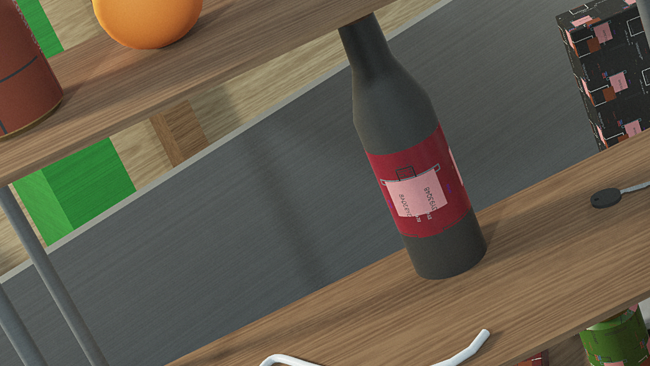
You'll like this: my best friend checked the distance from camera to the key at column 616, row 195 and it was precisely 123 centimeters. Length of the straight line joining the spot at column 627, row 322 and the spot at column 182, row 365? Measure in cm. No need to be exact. 54 centimeters.
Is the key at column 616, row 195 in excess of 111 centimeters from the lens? Yes.
